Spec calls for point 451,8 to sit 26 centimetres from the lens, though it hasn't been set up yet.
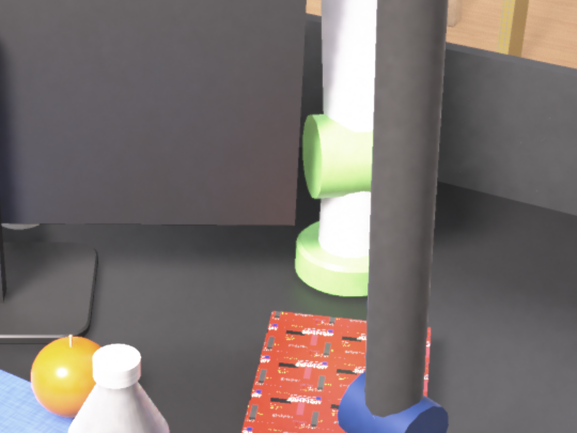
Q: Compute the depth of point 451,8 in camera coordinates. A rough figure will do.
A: 424 centimetres
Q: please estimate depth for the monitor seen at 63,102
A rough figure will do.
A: 114 centimetres
